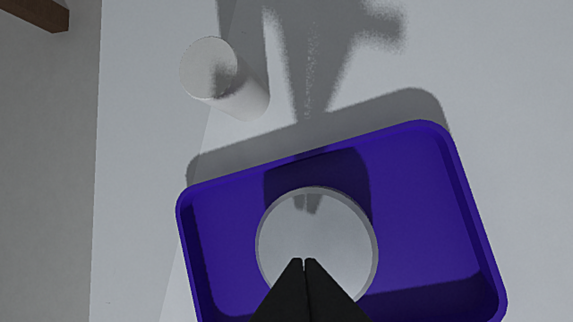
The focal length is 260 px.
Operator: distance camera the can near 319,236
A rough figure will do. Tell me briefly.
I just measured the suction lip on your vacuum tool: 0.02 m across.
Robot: Maybe 0.17 m.
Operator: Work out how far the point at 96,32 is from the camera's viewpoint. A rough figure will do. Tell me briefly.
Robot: Maybe 1.38 m.
